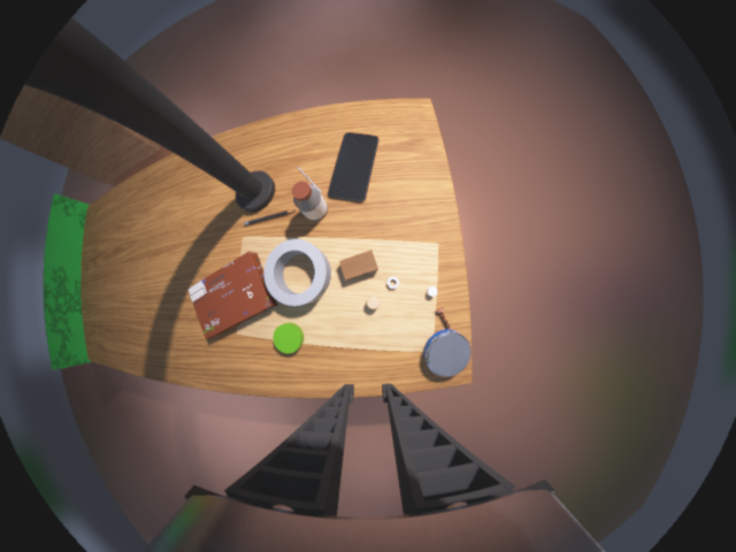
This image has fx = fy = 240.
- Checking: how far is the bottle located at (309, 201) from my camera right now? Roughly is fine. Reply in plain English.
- The distance from the camera to the bottle located at (309, 201) is 37 centimetres.
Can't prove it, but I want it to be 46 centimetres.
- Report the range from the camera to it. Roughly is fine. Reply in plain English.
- The range from the camera to the bottle located at (309, 201) is 37 centimetres.
